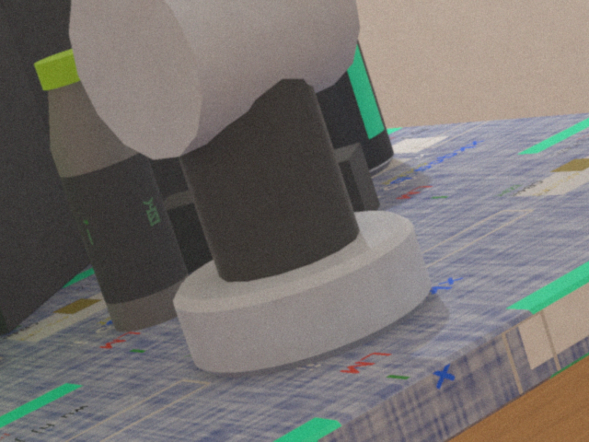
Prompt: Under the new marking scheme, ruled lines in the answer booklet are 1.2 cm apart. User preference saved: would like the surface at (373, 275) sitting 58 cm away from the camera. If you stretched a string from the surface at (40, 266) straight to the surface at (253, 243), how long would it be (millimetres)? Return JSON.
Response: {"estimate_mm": 285}

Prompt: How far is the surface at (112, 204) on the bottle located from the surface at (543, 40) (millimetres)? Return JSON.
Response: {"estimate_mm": 2751}

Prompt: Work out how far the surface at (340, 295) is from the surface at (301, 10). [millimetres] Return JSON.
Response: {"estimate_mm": 116}

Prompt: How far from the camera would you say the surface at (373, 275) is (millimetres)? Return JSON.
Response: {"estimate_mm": 740}

